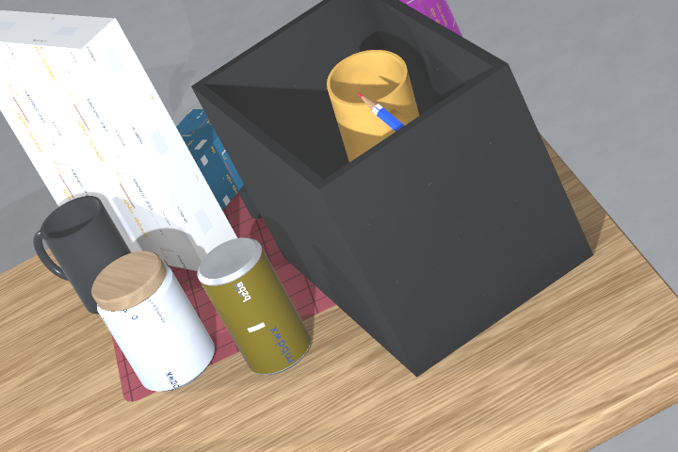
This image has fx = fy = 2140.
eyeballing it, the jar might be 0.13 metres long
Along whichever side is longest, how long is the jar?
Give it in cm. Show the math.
Distance from the camera ~ 206.2 cm
Endpoints: (116, 260), (189, 382)
Apparent size = sqrt((189 - 116)**2 + (382 - 260)**2) = 142 px
True size = distance from the camera * apparent size / focal length = 206.2 * 142 / 2140 = 13.7 cm
